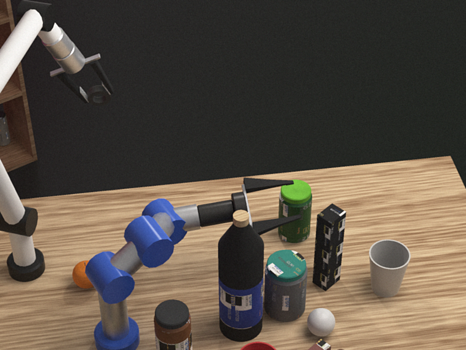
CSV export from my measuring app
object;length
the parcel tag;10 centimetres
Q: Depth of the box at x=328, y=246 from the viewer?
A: Approximately 211 centimetres.
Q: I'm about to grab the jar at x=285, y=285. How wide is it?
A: 8 centimetres wide.
